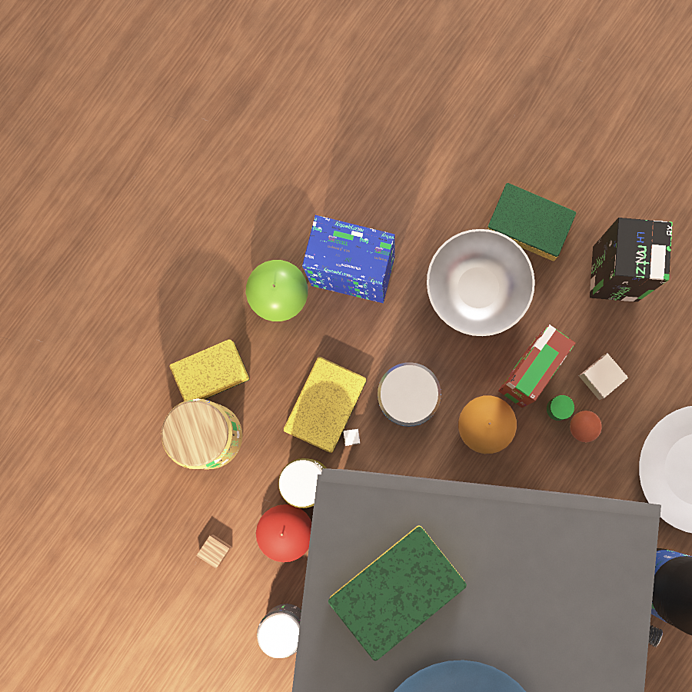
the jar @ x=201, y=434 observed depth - 152.8 centimeters
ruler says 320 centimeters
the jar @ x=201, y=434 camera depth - 320 centimeters
